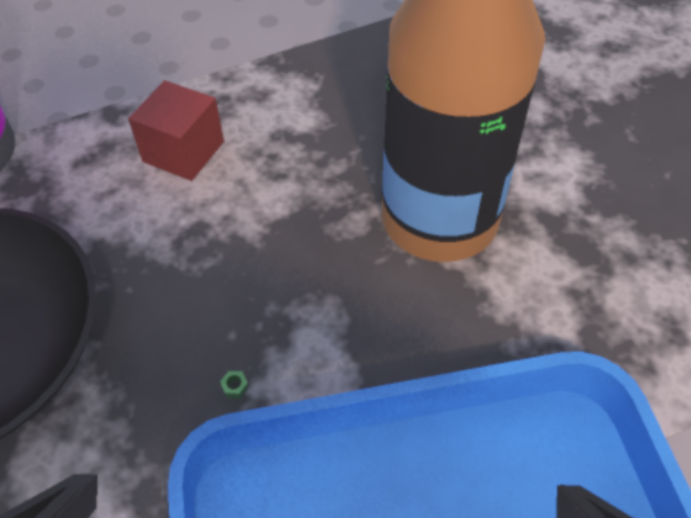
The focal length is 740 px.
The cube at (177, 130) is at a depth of 13.6 inches.
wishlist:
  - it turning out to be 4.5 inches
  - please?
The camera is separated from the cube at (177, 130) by 13.6 inches.
